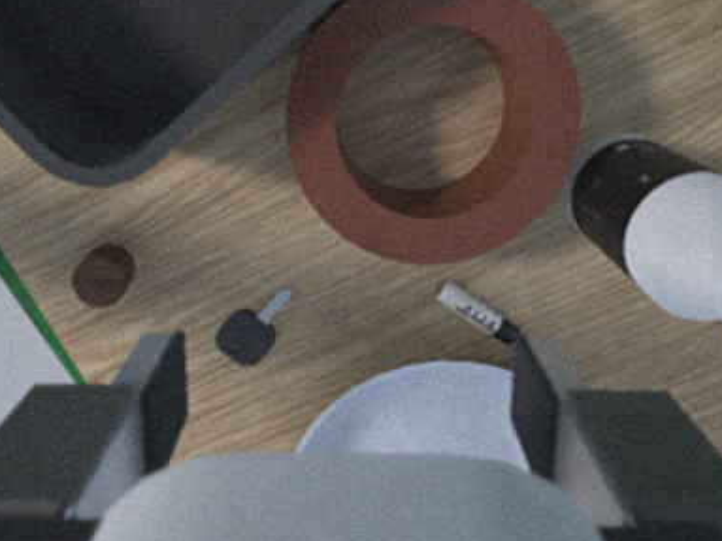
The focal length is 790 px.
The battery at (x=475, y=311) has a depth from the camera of 375 mm.
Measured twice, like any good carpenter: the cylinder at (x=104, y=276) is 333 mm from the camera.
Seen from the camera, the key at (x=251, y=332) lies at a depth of 363 mm.
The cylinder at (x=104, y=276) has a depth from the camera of 333 mm.
